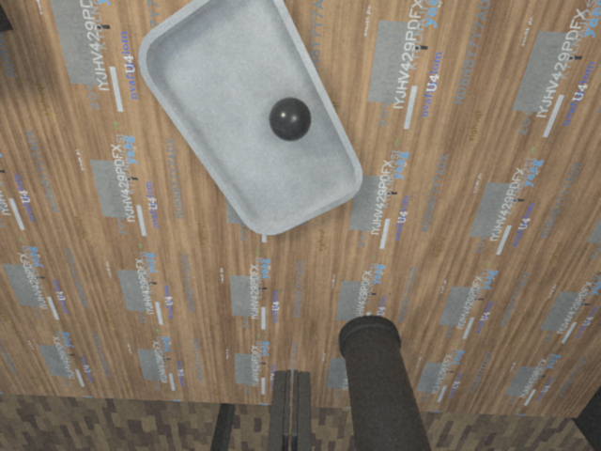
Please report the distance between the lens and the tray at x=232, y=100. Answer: About 34 cm.
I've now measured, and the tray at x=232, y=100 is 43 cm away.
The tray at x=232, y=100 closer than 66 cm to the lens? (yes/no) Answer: Yes.
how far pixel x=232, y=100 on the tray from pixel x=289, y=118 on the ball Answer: About 9 cm.
